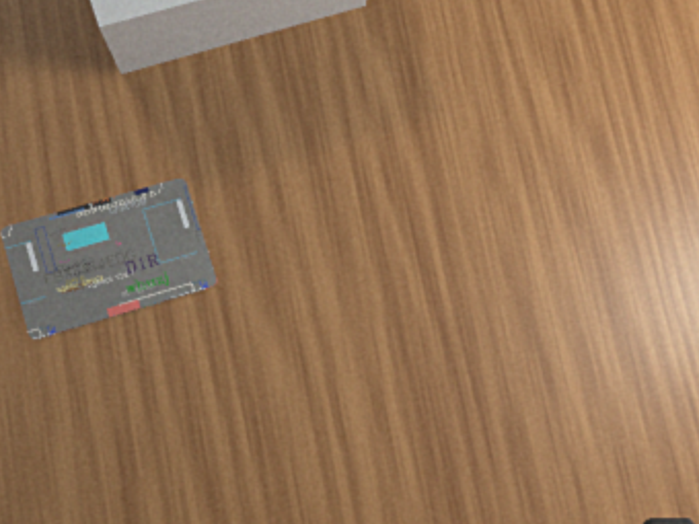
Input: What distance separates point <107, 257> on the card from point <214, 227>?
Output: 50 millimetres
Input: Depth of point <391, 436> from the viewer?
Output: 321 millimetres
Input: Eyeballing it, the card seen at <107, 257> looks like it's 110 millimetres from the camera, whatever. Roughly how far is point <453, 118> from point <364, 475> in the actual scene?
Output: 177 millimetres
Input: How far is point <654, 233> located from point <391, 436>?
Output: 163 millimetres
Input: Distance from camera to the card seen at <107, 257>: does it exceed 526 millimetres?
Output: no
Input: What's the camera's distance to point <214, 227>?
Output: 339 millimetres
